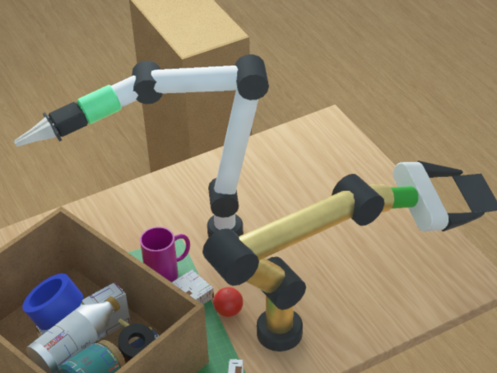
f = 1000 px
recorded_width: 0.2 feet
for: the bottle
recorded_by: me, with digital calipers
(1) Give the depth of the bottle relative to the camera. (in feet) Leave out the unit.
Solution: 5.4
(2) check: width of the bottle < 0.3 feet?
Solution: yes
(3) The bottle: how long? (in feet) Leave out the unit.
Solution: 0.6
